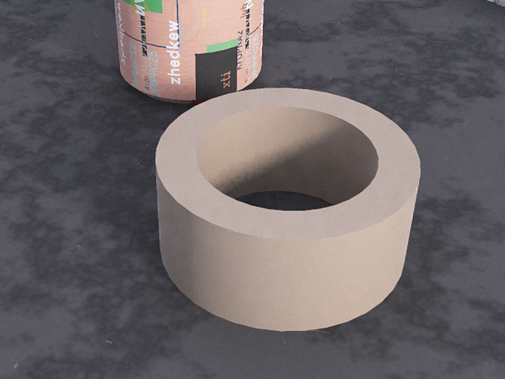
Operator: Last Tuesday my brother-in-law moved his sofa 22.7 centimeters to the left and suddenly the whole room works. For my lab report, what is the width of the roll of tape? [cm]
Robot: 10.3 cm
